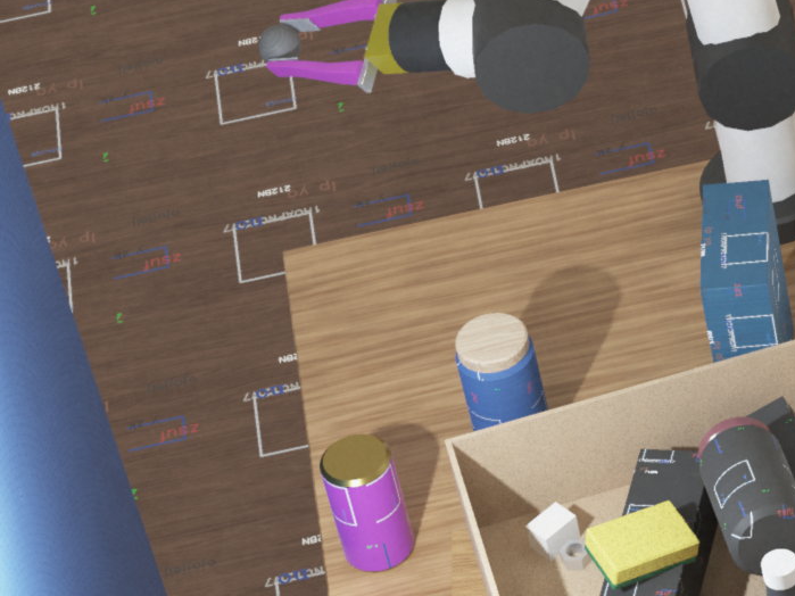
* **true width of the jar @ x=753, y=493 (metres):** 0.07
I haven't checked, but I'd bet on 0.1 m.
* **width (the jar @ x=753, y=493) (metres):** 0.07
